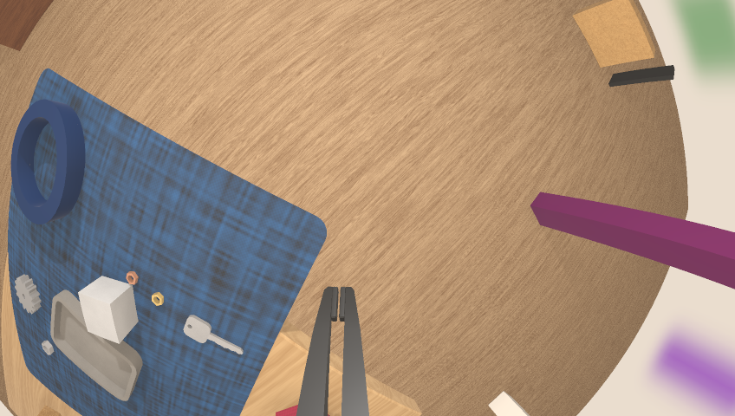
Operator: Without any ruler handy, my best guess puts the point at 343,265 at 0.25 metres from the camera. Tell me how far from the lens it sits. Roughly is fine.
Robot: 0.99 metres
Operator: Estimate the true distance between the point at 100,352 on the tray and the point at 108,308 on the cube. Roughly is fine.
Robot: 0.11 metres
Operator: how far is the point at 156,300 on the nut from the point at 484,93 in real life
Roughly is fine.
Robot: 1.22 metres
